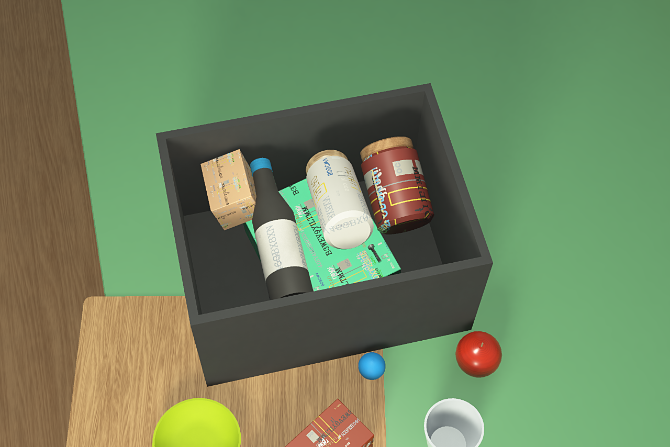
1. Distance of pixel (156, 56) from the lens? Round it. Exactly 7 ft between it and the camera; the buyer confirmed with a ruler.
7 ft.
